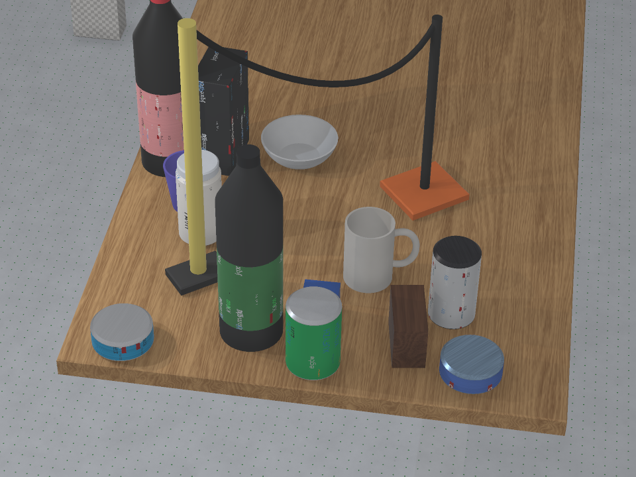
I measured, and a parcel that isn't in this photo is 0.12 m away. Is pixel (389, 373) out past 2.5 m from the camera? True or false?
False
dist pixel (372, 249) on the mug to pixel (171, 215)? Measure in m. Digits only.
0.35
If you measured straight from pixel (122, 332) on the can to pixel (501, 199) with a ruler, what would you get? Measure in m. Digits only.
0.64
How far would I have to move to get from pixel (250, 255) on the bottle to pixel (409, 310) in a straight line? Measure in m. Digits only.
0.24
